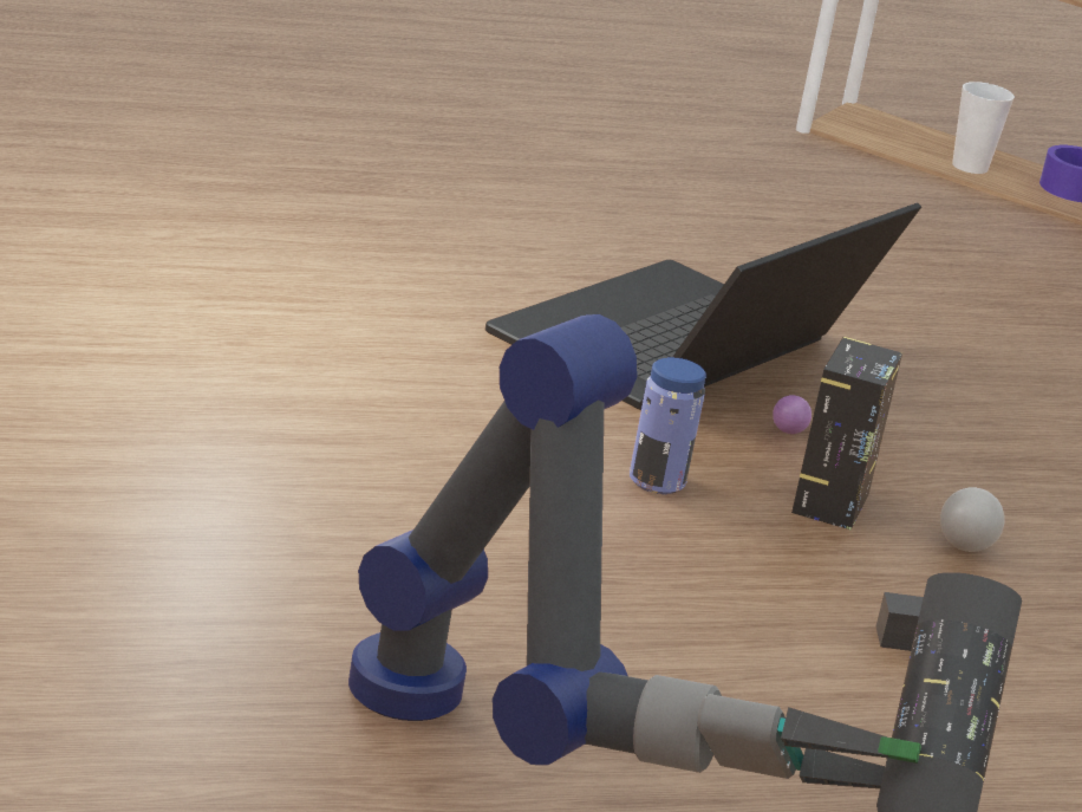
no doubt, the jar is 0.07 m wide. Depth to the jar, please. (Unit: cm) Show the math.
Actual span ~ 7.0 cm (your figure)
Edge pixels: (639, 420), (696, 431)
Span in the image = sqrt((696 - 639)**2 + (431 - 420)**2) = 58 px
Focal length ~ 2770 px
Distance from the camera = focal length * actual span / span in the image = 2770 * 7.0 / 58 = 334.3 cm
